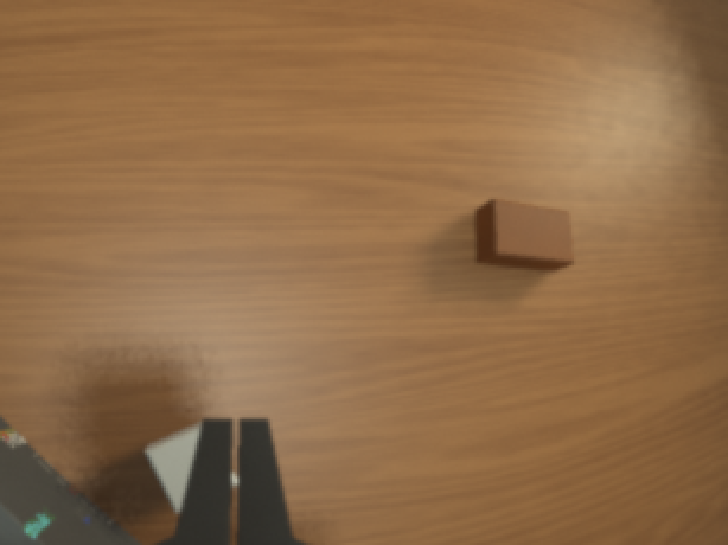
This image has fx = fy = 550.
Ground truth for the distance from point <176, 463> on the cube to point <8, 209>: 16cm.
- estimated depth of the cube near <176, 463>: 22cm.
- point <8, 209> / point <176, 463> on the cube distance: 16cm.
